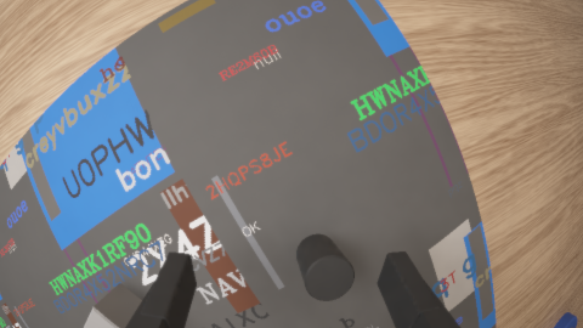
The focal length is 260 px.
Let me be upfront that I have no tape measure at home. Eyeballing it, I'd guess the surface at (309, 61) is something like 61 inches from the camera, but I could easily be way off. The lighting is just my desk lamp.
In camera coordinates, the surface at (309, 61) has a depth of 6 inches.
